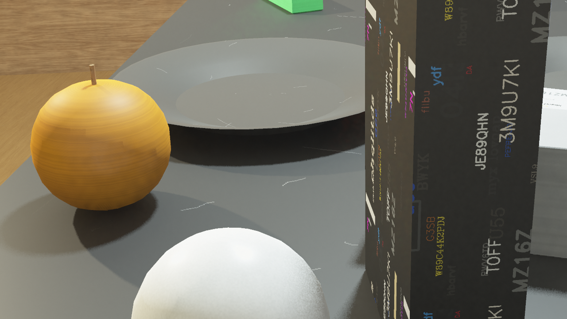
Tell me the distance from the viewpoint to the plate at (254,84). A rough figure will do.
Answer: 63 centimetres.
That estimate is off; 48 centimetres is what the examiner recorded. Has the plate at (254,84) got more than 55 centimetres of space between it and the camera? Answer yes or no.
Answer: No.
